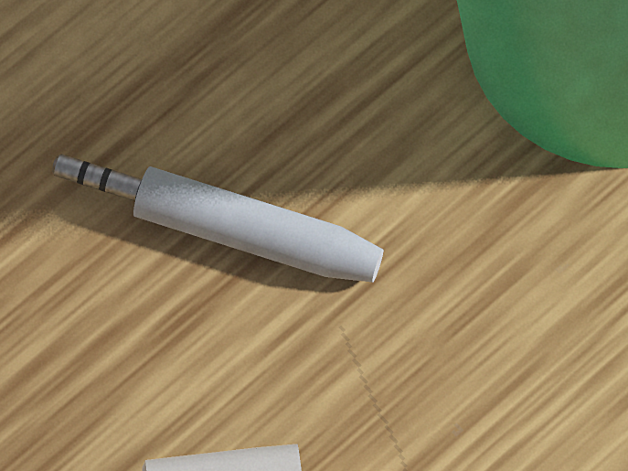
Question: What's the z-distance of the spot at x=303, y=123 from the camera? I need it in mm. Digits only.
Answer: 709

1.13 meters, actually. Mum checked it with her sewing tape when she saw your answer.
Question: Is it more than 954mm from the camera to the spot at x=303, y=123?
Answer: Yes.

